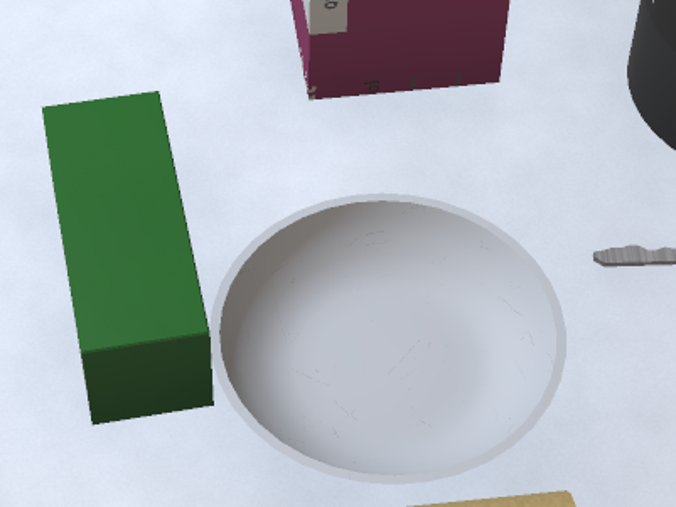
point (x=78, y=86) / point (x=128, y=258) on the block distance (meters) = 0.11
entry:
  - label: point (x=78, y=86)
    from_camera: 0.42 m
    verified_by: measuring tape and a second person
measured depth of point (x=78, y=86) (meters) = 0.42
